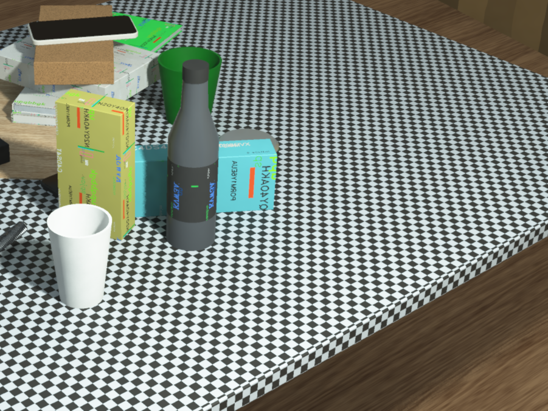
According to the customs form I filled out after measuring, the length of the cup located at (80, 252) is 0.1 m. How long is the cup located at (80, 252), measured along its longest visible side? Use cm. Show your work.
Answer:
Real size ≈ 10.0 cm (given)
So the length is 10.0 cm.
